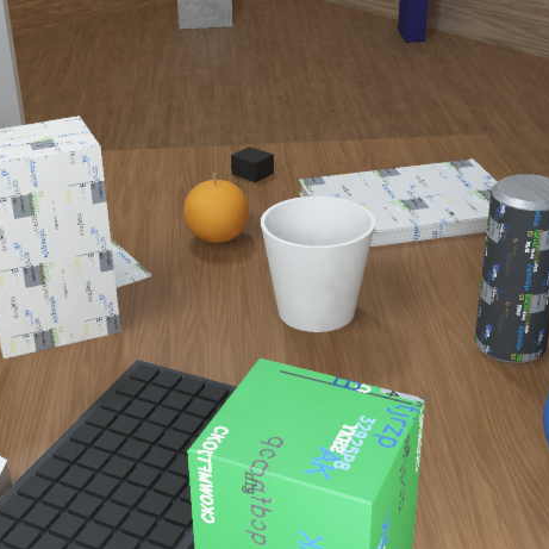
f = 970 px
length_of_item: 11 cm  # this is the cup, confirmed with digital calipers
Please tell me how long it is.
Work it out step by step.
Actual size ≈ 11.0 cm (from the question)
Answer: 11.0 cm
